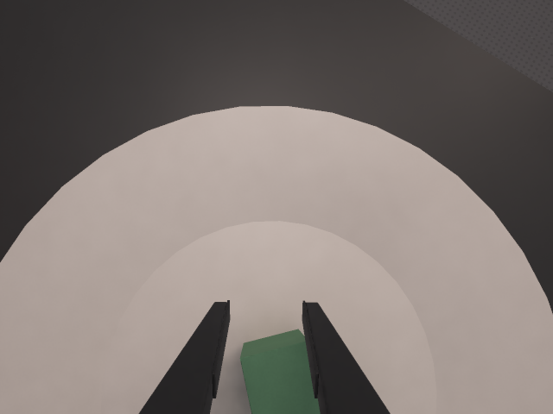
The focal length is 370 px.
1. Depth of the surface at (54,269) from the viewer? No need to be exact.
Roughly 17 centimeters from the viewpoint.
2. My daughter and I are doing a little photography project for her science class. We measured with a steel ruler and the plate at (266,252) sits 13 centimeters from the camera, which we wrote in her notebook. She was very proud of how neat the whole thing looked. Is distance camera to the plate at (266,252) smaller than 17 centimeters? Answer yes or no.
Yes
